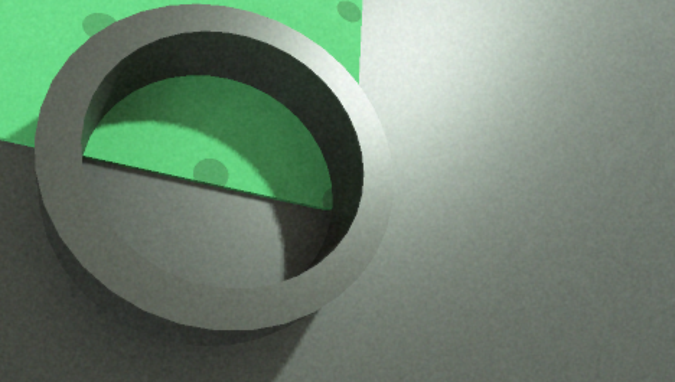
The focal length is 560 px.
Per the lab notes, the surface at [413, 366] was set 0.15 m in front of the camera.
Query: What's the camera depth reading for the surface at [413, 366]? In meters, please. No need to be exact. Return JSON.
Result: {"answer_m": 0.15}
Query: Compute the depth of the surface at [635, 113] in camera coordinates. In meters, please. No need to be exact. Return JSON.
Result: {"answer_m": 0.23}
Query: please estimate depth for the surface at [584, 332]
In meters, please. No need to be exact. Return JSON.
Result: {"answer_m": 0.18}
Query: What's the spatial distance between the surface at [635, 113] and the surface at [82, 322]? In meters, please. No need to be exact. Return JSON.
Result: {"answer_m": 0.22}
